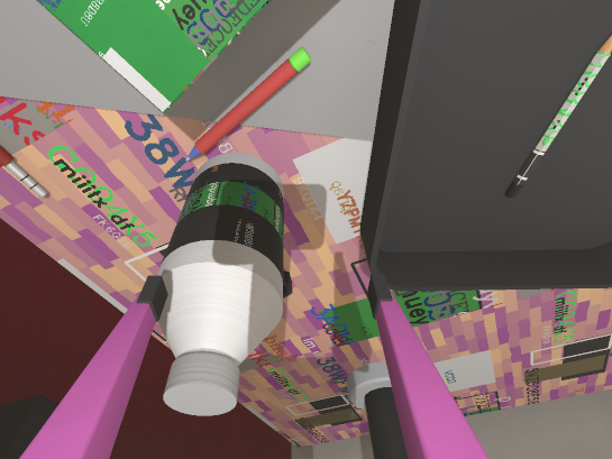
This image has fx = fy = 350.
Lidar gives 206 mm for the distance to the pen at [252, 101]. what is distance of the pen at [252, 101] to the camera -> 206 mm.
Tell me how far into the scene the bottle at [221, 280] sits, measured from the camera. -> 155 mm.
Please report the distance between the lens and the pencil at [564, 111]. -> 221 mm.
